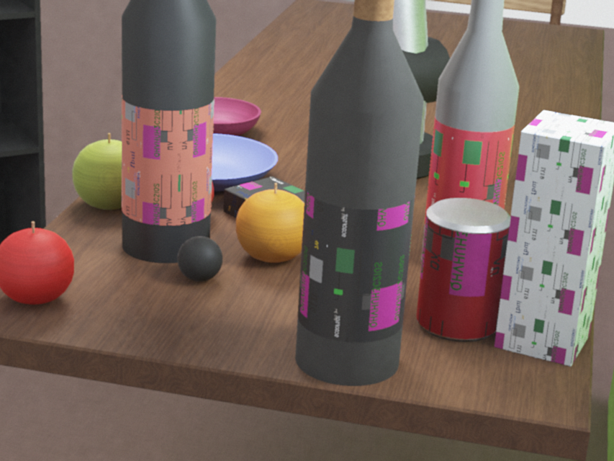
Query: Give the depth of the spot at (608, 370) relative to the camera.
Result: 265.6 centimetres.
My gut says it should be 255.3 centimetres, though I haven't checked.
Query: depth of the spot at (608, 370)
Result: 265.6 centimetres.
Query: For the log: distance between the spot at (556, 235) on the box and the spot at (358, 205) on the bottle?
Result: 18.6 centimetres.
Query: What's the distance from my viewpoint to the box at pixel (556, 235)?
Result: 106.3 centimetres.
